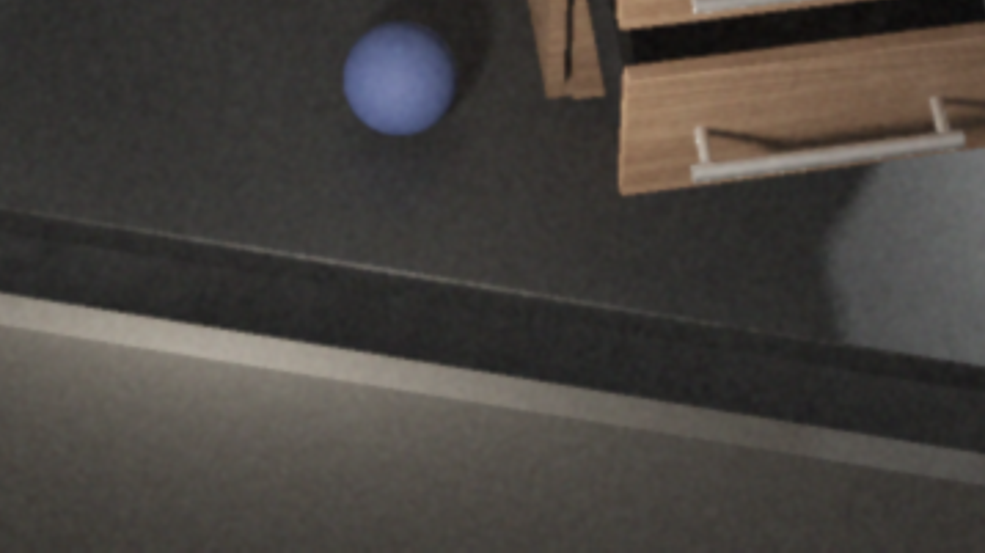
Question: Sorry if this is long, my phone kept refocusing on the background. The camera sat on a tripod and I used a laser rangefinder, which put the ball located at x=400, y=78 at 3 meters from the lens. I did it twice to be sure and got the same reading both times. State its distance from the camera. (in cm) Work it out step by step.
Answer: Depth = 300.0 cm (your figure)
So the depth is 300.0 cm.
